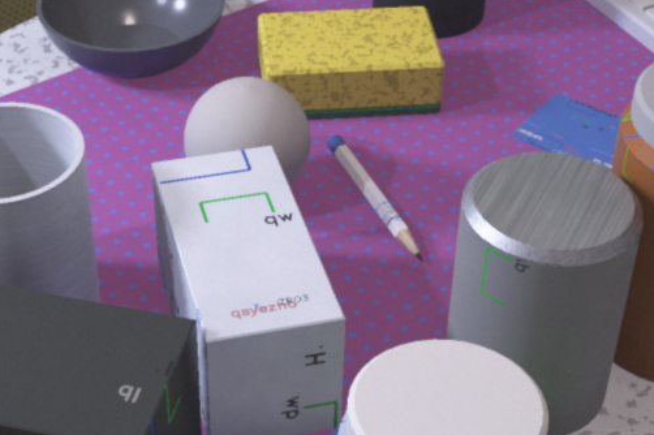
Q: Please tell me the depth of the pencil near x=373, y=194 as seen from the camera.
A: Depth: 0.762 m.
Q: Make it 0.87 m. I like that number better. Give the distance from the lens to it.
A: Roughly 0.762 m.
